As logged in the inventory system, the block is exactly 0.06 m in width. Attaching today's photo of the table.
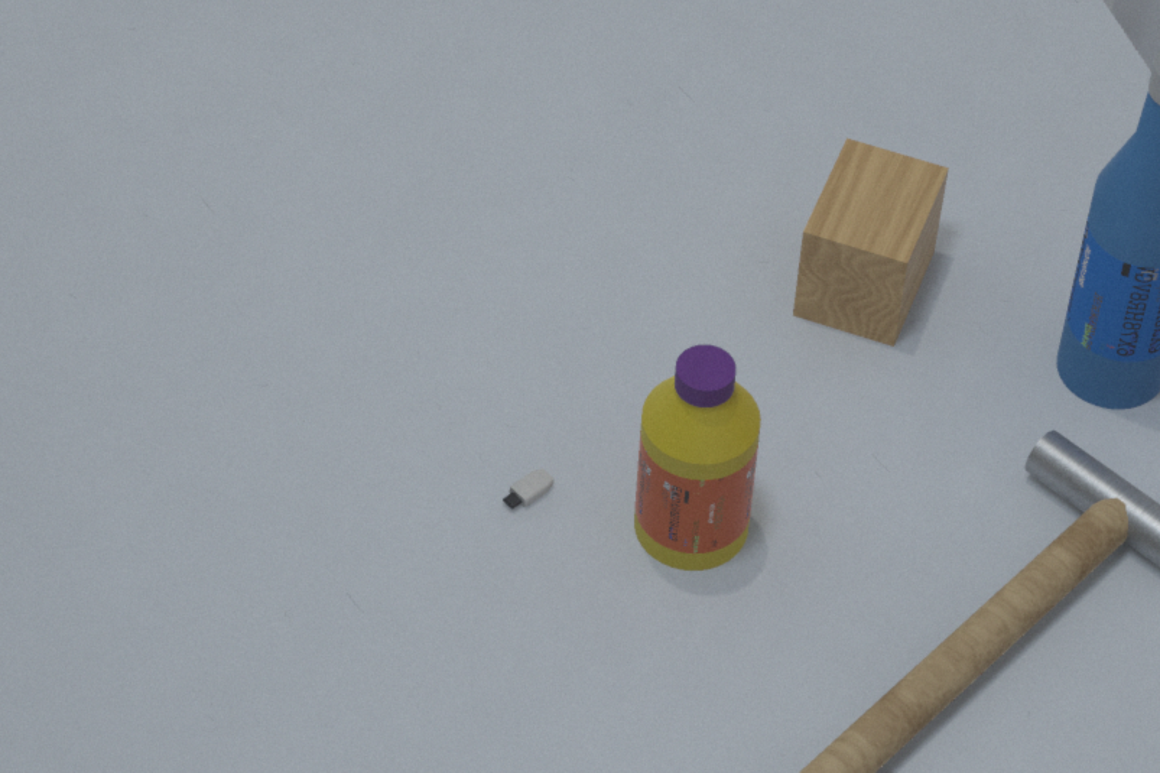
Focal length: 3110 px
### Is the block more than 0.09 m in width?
No.

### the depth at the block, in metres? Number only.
1.38

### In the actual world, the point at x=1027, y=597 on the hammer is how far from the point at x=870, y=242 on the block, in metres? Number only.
0.18

